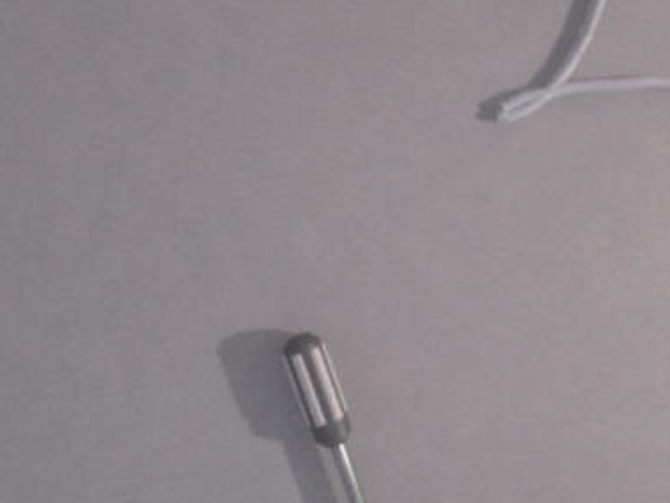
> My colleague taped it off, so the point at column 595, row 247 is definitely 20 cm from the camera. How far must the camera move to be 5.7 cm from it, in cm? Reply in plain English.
It works out to 14.3 cm.
